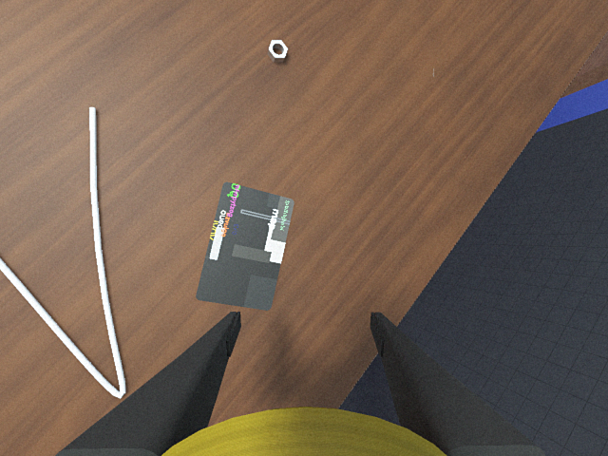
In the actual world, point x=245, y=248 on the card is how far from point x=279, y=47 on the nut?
The straight-line distance between point x=245, y=248 on the card and point x=279, y=47 on the nut is 15.6 centimeters.
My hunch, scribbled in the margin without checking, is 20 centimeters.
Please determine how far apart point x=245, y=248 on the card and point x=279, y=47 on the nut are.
As the crow flies, point x=245, y=248 on the card to point x=279, y=47 on the nut is 15.6 centimeters.
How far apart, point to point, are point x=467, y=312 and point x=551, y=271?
Measured in 3D, the distance from point x=467, y=312 to point x=551, y=271 is 16 centimeters.
